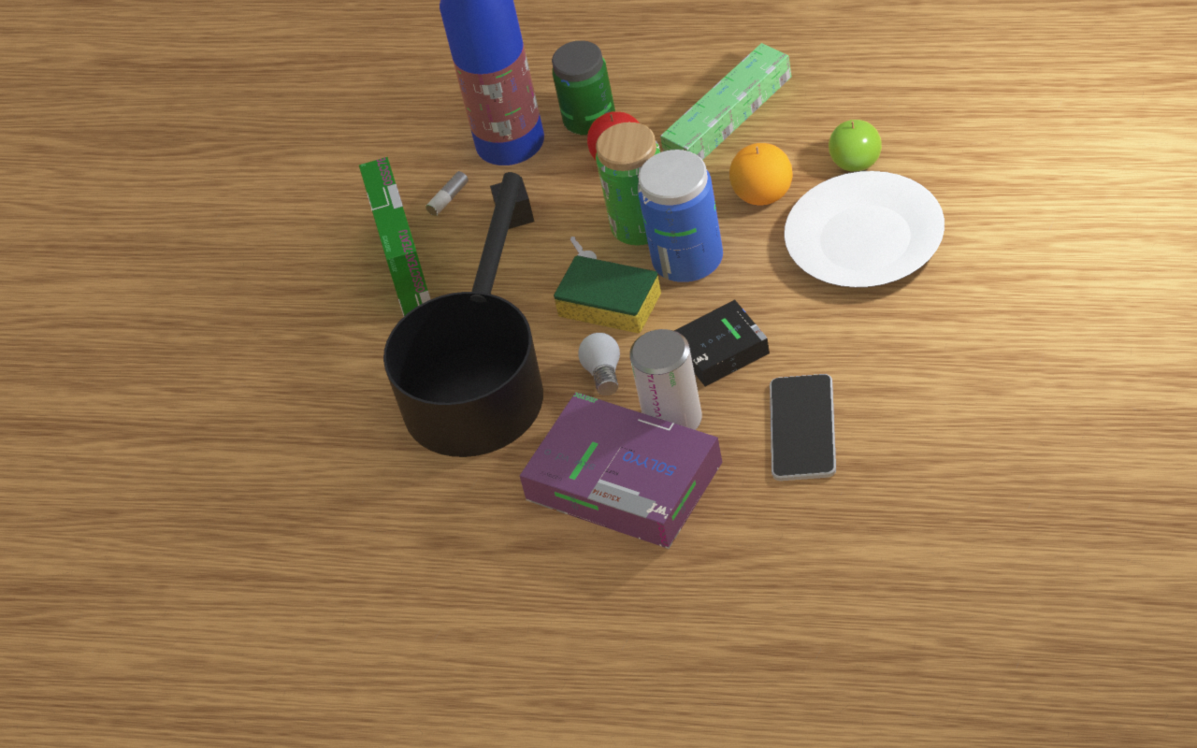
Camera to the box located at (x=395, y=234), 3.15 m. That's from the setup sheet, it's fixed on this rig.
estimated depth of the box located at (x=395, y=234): 3.15 m.
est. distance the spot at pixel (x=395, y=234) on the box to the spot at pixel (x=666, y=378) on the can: 0.42 m.
